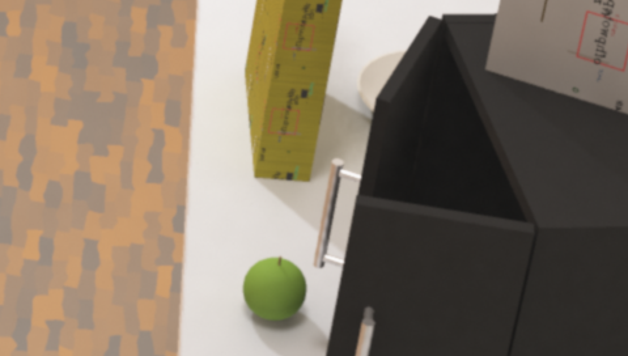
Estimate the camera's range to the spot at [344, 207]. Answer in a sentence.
The spot at [344, 207] has a depth from the camera of 3.94 meters.

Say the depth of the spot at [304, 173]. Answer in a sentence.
The spot at [304, 173] has a depth from the camera of 3.96 meters.

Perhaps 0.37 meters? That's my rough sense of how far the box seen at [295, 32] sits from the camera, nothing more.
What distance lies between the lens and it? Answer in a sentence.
The camera sees the box seen at [295, 32] at a depth of 3.86 meters.

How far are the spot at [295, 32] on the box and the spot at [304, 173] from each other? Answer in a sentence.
Measured point to point, the spot at [295, 32] on the box and the spot at [304, 173] are 0.17 meters apart.

